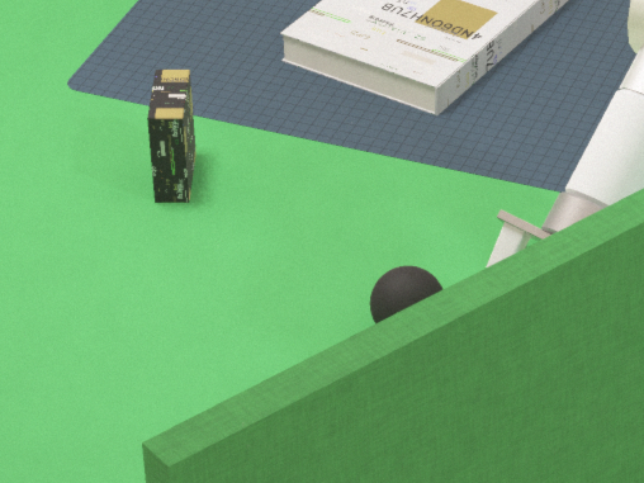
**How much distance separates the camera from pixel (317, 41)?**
Its depth is about 228 cm.

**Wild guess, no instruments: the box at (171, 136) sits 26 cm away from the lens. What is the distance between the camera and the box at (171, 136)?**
211 cm, roughly.

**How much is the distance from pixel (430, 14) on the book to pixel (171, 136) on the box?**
It comes to 31 cm.

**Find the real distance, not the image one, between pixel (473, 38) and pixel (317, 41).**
About 13 cm, straight-line.

